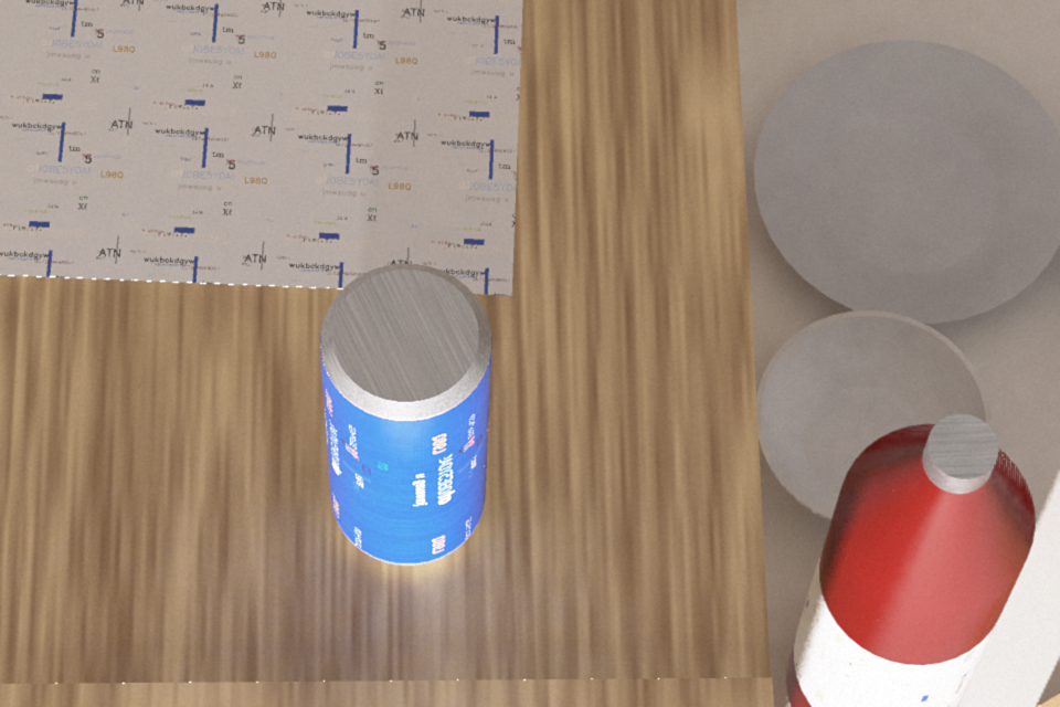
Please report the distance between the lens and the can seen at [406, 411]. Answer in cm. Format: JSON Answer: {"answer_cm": 100.5}
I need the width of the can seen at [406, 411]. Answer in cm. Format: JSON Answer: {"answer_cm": 5.2}
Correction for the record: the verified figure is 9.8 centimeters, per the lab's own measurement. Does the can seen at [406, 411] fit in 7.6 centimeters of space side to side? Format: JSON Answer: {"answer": false}
